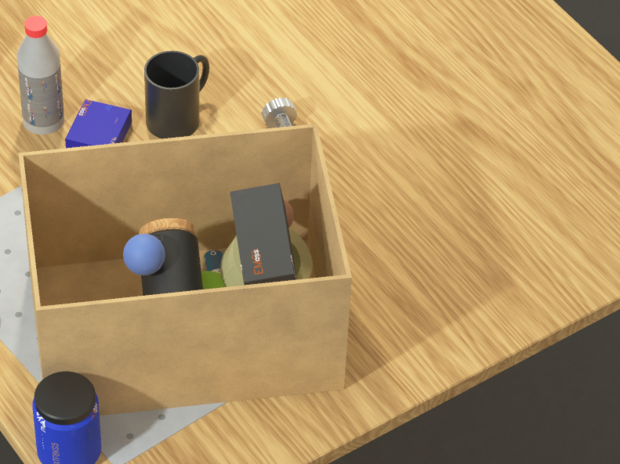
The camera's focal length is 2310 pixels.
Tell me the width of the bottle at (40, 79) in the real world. Roughly 6 cm.
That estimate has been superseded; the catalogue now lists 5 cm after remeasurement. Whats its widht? 5 cm.
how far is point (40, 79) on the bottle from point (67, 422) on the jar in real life Roughly 52 cm.
